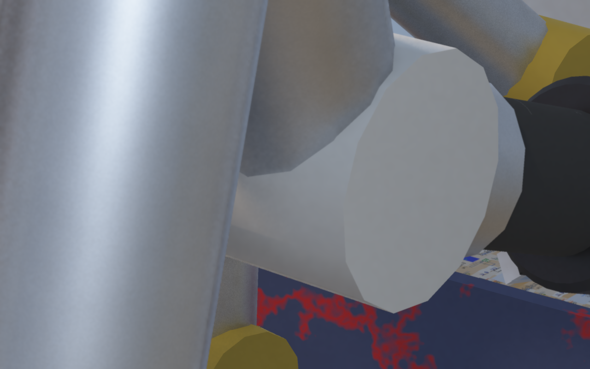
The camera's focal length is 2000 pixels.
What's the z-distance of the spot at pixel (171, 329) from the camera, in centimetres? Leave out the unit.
48
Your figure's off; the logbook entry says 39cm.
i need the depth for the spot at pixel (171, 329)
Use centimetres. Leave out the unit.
39
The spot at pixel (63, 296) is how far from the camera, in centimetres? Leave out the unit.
38.1
